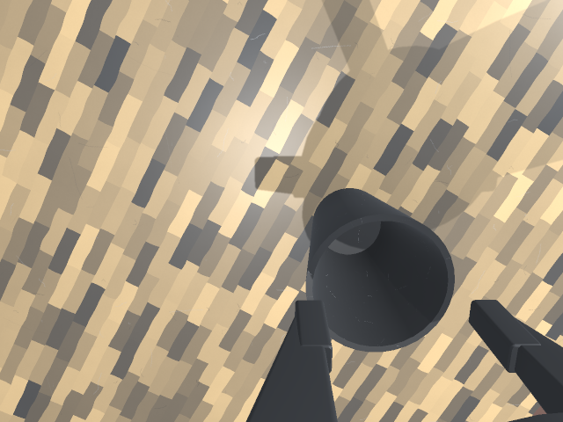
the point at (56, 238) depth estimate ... 29.2 cm
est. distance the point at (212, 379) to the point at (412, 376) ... 14.3 cm
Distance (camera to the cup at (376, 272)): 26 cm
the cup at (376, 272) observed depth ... 26 cm
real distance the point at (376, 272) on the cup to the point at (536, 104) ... 14.2 cm
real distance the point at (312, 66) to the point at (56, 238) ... 19.3 cm
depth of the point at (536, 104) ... 26.9 cm
